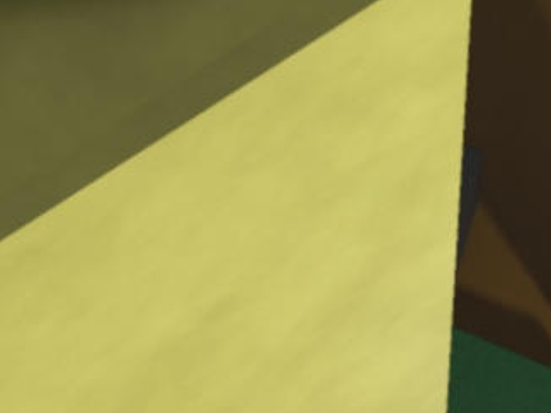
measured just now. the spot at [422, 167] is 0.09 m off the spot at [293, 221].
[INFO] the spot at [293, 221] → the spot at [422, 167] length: 0.09 m
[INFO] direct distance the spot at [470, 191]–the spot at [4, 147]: 1.037 m
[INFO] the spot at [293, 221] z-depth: 1.462 m
